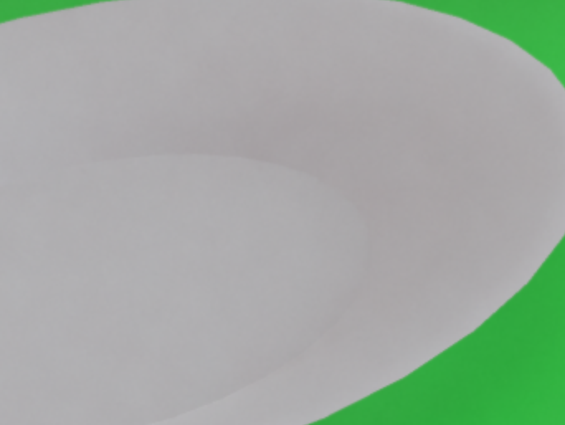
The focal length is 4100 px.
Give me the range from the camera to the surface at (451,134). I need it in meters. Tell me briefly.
Roughly 0.567 m from the viewpoint.
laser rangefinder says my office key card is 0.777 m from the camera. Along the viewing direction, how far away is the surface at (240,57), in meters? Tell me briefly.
The depth is 0.601 m.
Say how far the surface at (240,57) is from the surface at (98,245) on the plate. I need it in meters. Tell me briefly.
The distance is about 0.044 m.
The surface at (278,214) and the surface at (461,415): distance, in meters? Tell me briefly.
My estimate is 0.06 m.
